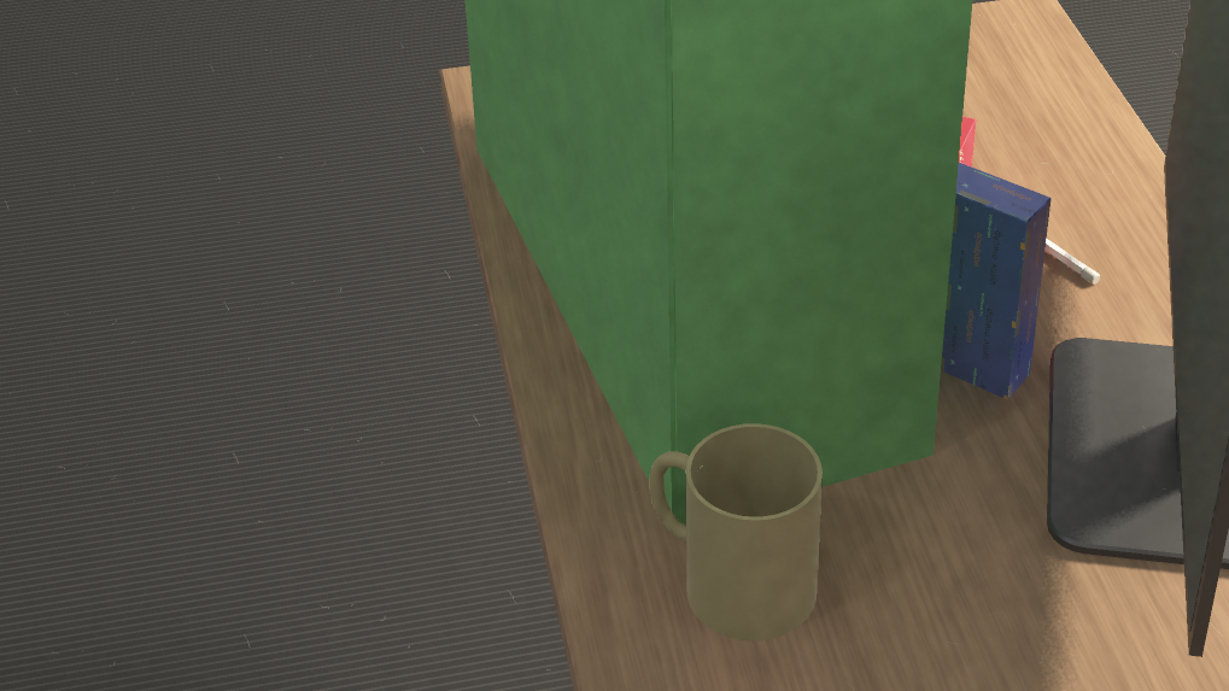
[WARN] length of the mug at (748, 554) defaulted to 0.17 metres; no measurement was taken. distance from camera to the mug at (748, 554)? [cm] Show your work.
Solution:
True size ≈ 13.8 cm
Edges: (717, 432), (791, 629)
Apparent size = √((791 − 717)² + (629 − 432)²) = 210 px
Focal length ≈ 2070 px
Depth = focal length × true size / apparent size = 2070 × 13.8 / 210 = 136.0 cm
